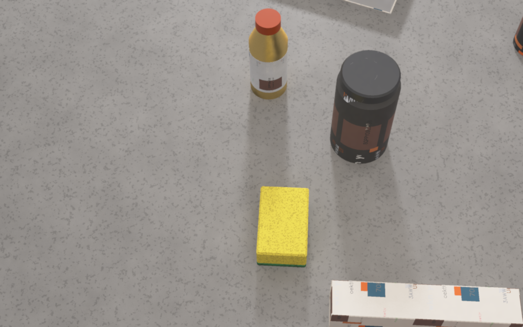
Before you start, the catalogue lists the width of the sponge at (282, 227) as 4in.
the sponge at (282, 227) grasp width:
4in.
